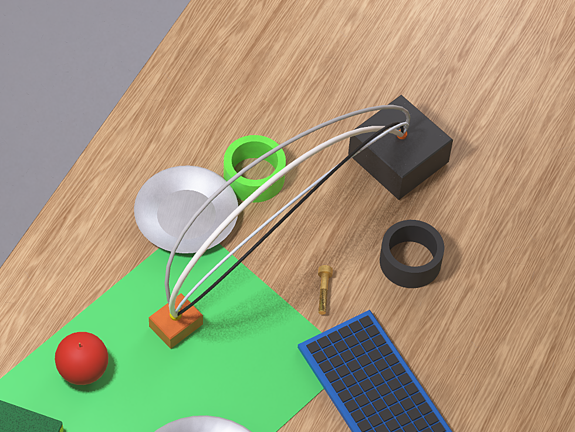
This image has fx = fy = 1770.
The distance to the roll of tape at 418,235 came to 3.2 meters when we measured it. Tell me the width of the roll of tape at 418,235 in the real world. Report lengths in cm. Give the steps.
Distance from the camera = 320.0 cm (given)
Edges: (381, 247), (441, 260)
Size in the image = sqrt((441 - 381)^2 + (260 - 247)^2) = 61 px
True size = distance from the camera * size in the image / focal length = 320.0 * 61 / 1770 = 11.0 cm
